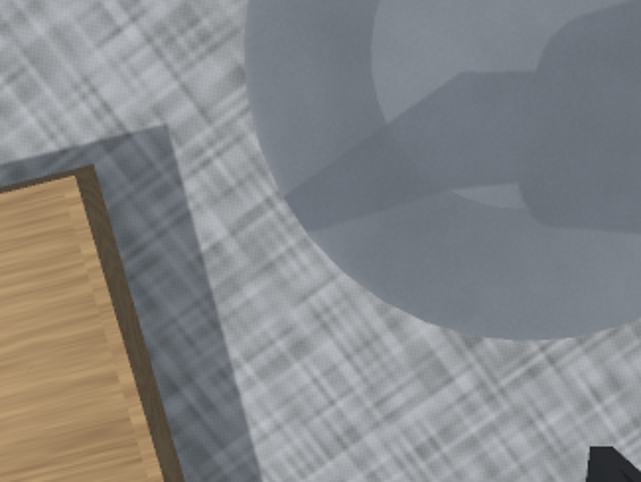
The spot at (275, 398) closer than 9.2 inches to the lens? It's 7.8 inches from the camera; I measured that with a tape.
Yes

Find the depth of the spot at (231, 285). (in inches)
7.6 inches from the camera.

